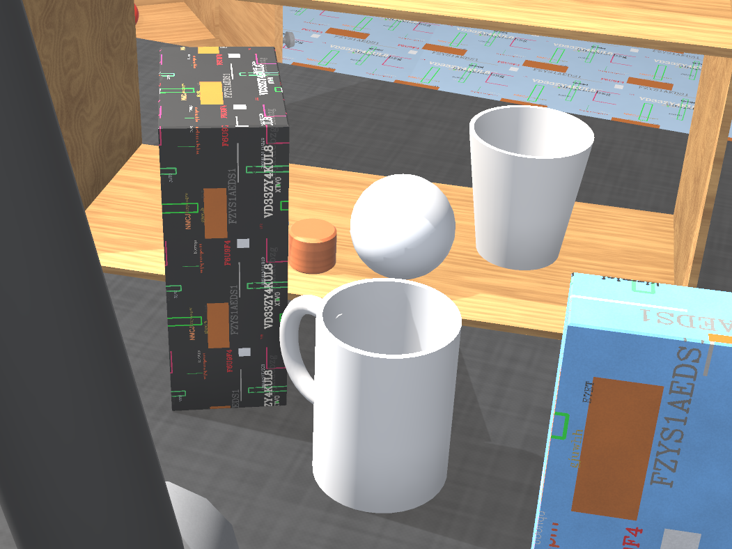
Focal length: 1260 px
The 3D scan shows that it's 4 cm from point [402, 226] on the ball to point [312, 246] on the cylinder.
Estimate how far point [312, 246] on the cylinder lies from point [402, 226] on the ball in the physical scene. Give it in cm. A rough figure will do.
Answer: 4 cm
